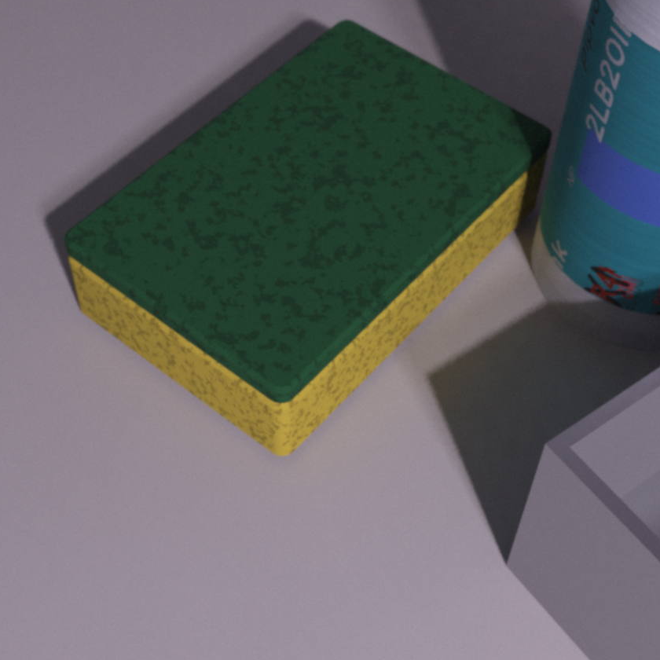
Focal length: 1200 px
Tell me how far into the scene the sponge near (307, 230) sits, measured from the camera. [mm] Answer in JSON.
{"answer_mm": 289}
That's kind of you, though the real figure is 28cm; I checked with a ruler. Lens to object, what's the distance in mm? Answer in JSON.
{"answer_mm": 280}
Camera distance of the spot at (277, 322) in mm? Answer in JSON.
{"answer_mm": 264}
